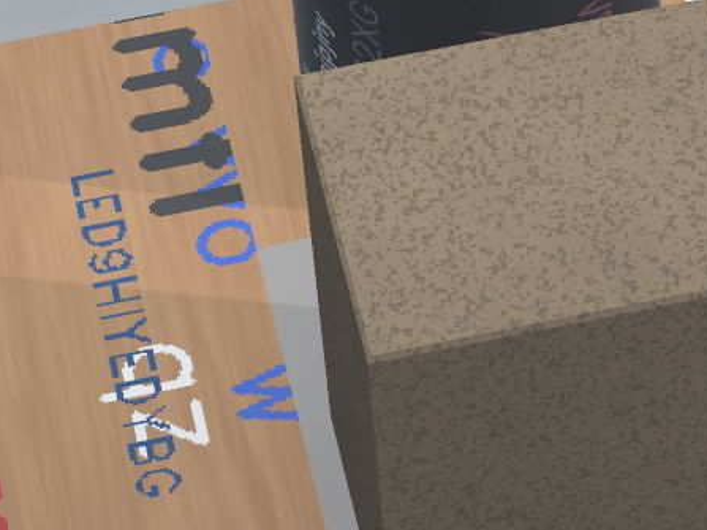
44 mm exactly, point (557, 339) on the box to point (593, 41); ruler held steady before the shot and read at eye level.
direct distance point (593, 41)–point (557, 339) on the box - 44 mm.
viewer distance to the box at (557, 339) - 439 mm.
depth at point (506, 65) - 462 mm.
